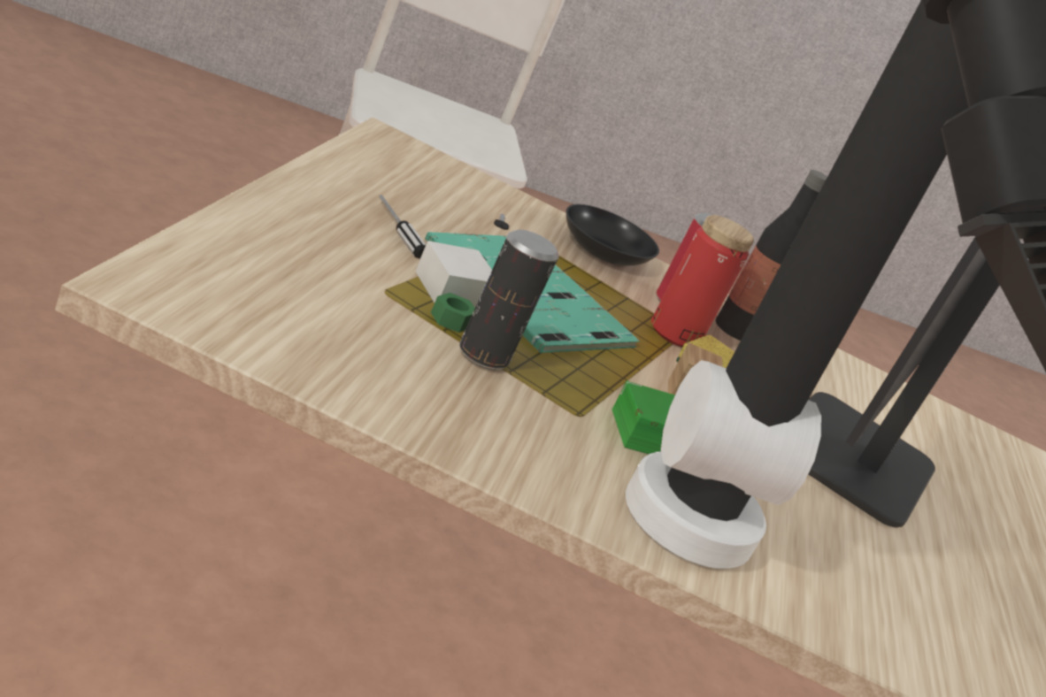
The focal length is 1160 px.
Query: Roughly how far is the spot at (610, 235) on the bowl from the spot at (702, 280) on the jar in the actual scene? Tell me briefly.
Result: Straight line: 28 centimeters.
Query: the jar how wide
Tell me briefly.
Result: 7 centimeters
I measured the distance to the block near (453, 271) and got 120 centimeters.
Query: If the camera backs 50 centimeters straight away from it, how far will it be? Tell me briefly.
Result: It works out to 170 centimeters.
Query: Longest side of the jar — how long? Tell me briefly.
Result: 16 centimeters.
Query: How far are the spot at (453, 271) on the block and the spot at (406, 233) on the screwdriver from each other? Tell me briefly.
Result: Straight line: 13 centimeters.
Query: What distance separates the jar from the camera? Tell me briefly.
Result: Depth: 134 centimeters.
